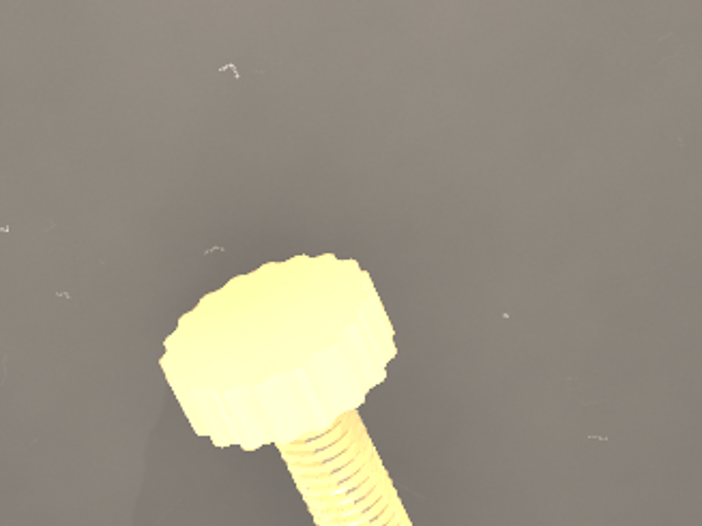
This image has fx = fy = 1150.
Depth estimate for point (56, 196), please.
about 253 millimetres
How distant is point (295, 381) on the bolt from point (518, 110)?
about 80 millimetres
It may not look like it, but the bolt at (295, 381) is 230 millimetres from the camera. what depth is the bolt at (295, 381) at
230 millimetres
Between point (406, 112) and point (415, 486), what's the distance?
about 100 millimetres
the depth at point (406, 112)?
about 260 millimetres
